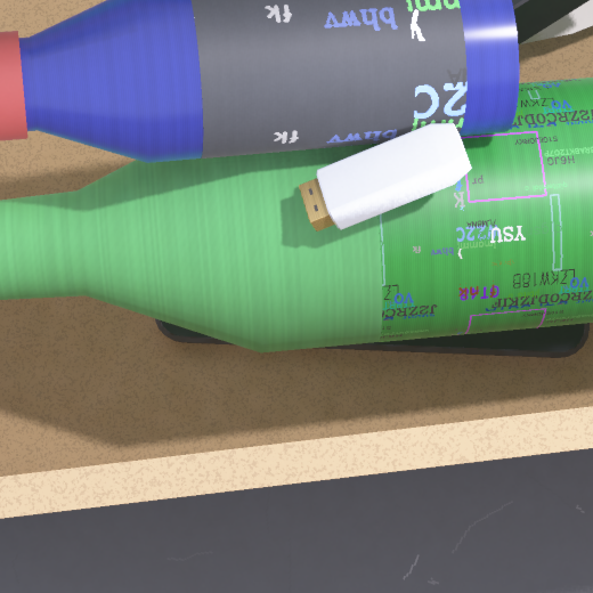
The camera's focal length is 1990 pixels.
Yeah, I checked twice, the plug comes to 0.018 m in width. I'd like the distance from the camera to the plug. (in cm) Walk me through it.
Actual span = 1.8 cm, as given
Opposite edges: (372, 147), (396, 206)
Span in pixels = sqrt((396 - 372)^2 + (206 - 147)^2) = 64 px
Depth = focal length * actual span / span in pixels = 1990 * 1.8 / 64 = 56.0 cm
